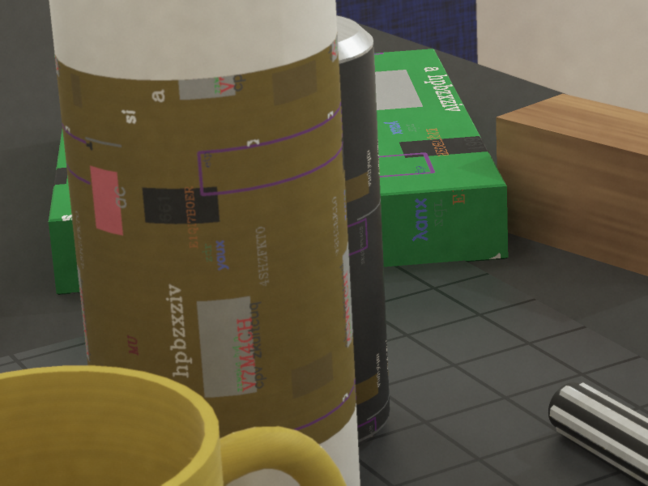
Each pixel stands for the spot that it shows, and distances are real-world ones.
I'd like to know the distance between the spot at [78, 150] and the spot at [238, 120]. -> 4.8 cm.
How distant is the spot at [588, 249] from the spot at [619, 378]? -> 11.4 cm.
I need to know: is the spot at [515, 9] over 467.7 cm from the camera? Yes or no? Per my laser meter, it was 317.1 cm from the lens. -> No.
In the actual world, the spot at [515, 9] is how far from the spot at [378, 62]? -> 229.5 cm.
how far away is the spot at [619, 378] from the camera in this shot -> 64.5 cm.
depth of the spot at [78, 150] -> 49.9 cm.
